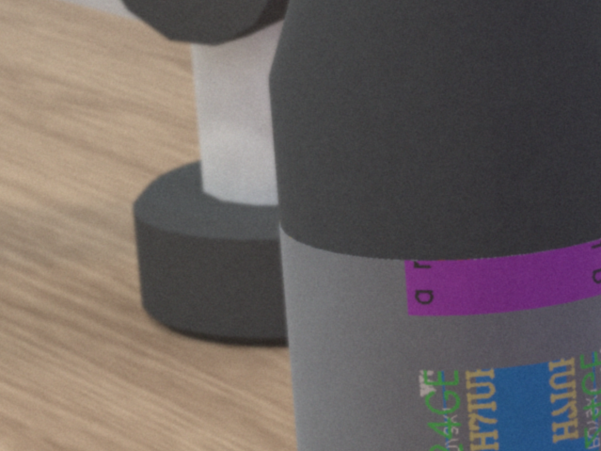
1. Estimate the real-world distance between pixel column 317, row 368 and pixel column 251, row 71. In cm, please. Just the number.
34.3
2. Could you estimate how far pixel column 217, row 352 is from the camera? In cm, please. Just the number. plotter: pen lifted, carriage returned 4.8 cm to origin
79.5
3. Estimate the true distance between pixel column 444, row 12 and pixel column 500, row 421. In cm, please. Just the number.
6.2
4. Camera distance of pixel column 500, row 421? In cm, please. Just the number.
44.4
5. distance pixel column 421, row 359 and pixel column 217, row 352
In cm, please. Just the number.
35.4
